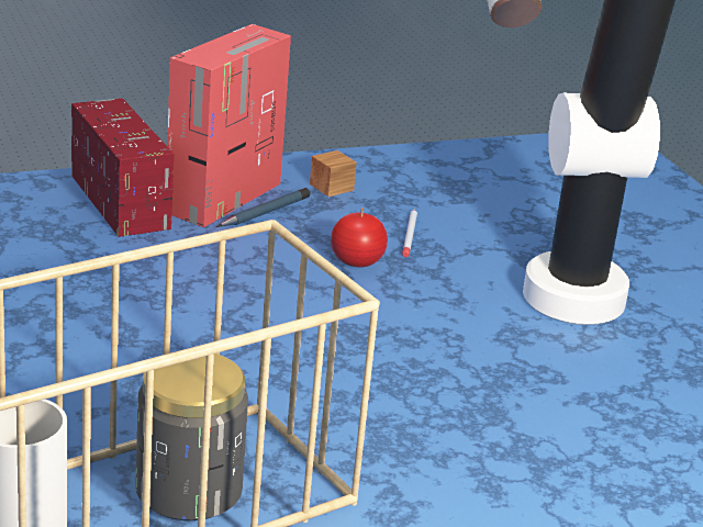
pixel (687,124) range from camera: 4030 millimetres
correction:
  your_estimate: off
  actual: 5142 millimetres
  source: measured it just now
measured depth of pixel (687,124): 5142 millimetres
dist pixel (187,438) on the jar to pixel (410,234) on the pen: 743 millimetres
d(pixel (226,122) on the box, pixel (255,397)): 497 millimetres
